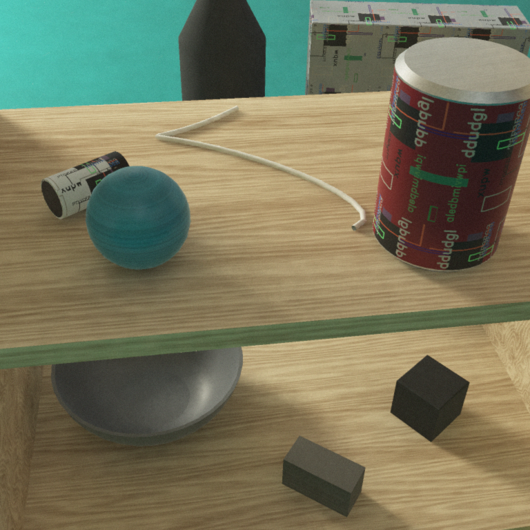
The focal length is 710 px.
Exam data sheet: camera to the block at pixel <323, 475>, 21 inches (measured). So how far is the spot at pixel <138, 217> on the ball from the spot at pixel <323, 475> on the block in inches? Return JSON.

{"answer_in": 10.8}

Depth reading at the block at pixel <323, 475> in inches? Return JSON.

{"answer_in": 21}

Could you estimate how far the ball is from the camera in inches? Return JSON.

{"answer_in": 14.1}

